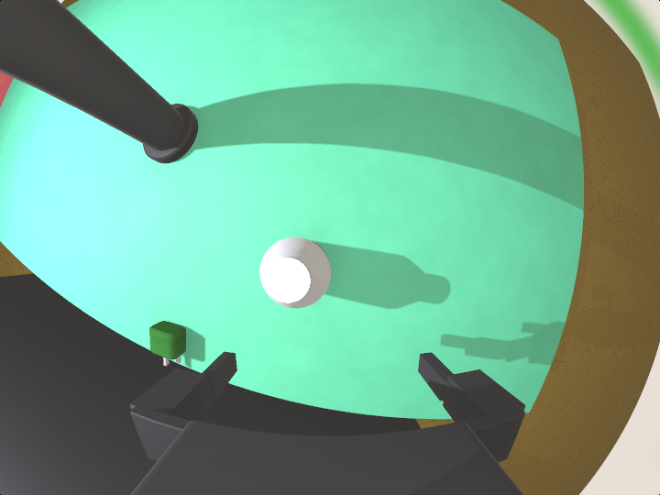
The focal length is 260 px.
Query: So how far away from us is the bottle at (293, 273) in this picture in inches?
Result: about 6.5 in
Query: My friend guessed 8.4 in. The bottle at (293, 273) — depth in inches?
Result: about 6.5 in
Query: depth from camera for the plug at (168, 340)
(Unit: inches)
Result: about 10.3 in
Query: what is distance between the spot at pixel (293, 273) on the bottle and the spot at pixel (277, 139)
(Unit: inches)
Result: about 8.5 in
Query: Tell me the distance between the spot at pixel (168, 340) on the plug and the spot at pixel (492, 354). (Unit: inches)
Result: about 18.1 in
